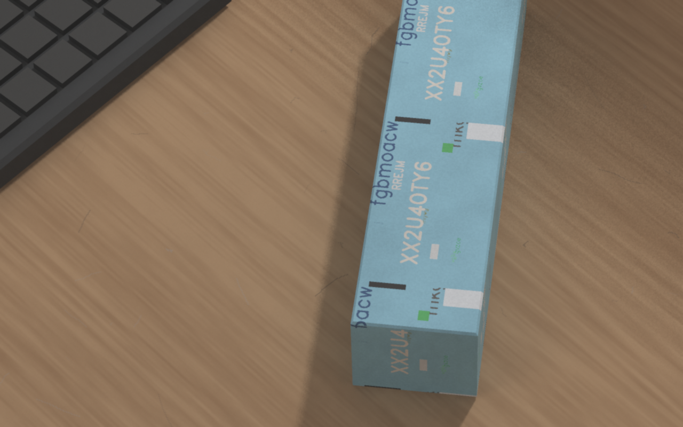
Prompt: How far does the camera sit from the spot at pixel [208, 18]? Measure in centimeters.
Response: approximately 124.5 centimetres

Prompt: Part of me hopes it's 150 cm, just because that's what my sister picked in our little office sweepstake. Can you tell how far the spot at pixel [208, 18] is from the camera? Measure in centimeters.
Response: approximately 124.5 centimetres

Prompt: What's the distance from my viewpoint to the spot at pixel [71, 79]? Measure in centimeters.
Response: approximately 121 centimetres

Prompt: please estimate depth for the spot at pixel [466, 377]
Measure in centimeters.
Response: approximately 112.3 centimetres

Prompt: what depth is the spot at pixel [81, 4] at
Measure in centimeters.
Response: approximately 123.1 centimetres

